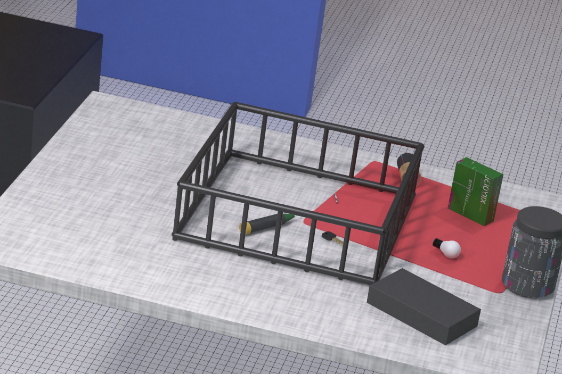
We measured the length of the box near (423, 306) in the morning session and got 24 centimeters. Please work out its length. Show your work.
Actual size = 24.0 cm (given)
No estimate is needed, so the answer is 24.0 cm.
